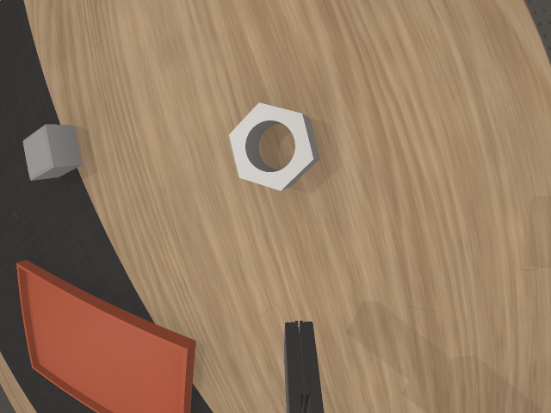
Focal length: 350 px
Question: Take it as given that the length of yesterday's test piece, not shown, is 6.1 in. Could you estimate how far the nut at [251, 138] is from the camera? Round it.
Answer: About 6 in

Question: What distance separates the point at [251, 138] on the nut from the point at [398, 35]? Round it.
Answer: About 3 in

